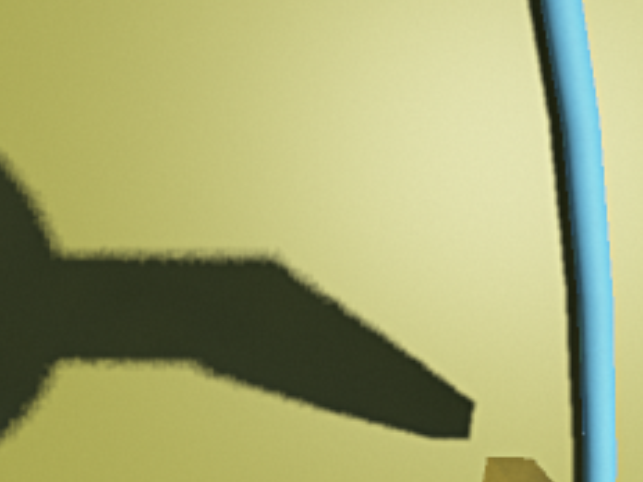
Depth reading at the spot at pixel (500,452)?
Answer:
Approx. 139mm.
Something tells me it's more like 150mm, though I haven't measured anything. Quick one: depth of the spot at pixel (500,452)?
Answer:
Approx. 139mm.
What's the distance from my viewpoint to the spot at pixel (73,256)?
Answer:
Approx. 118mm.
